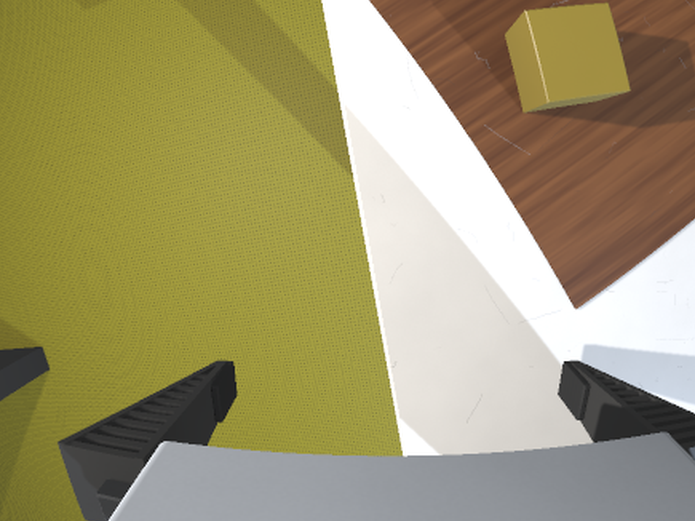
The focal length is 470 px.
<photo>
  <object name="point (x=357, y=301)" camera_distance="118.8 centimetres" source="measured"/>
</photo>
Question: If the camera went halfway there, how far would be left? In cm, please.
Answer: 59.4 centimetres

